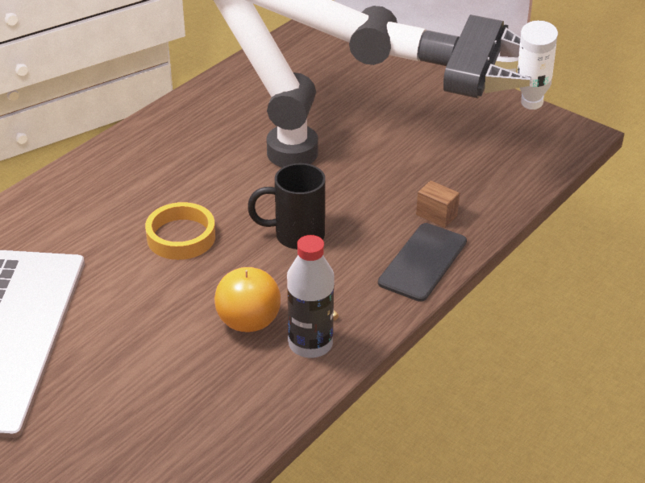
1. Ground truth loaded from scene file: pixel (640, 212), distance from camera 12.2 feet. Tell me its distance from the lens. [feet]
12.2
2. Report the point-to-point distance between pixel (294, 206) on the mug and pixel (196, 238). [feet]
0.6
